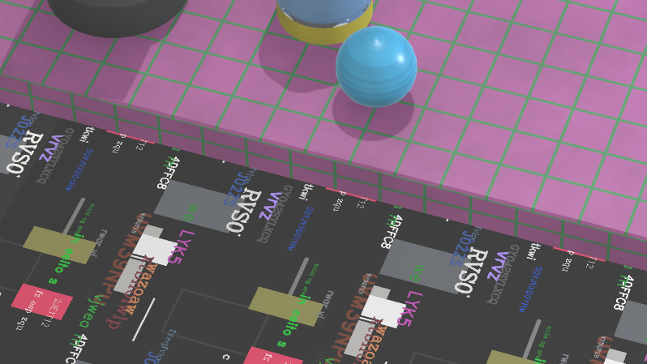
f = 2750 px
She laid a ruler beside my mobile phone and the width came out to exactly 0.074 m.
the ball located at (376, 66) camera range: 1.62 m
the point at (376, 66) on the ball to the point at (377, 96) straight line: 0.02 m
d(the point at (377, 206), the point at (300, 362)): 0.18 m
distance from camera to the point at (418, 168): 1.63 m
